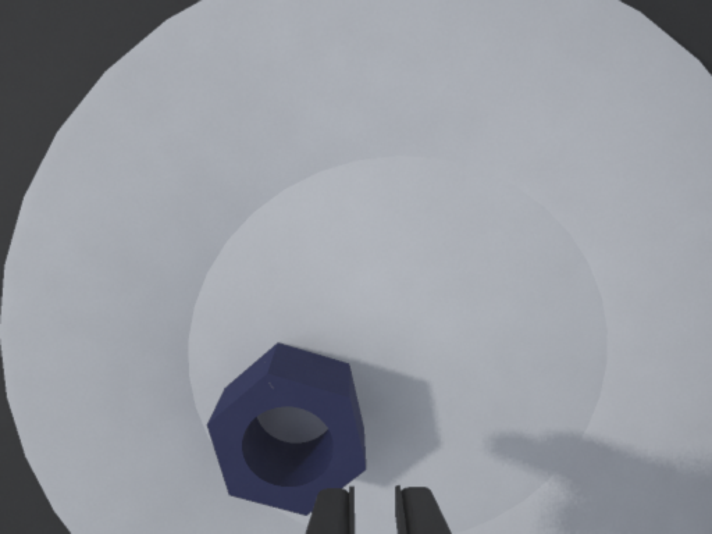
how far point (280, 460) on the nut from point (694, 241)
Approximately 5.1 inches.
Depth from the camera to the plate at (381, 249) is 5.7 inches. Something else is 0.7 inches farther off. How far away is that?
6.4 inches.
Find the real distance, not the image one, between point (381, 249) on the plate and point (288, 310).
Approximately 1.3 inches.
